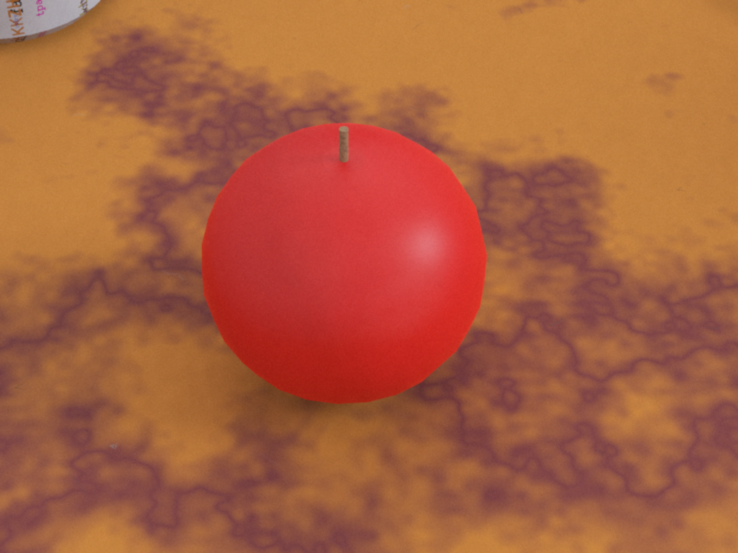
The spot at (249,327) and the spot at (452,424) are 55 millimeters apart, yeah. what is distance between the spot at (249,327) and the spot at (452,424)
I'll go with the given 55 millimeters.

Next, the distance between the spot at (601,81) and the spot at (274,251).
It comes to 167 millimeters.

